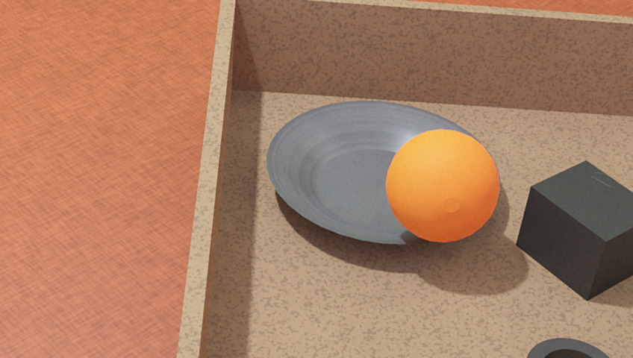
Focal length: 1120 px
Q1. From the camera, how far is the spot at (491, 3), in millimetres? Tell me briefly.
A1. Roughly 892 mm from the viewpoint.

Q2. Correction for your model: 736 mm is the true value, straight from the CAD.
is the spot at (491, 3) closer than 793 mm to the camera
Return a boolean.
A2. True

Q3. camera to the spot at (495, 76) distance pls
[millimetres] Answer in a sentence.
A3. That's 621 mm.

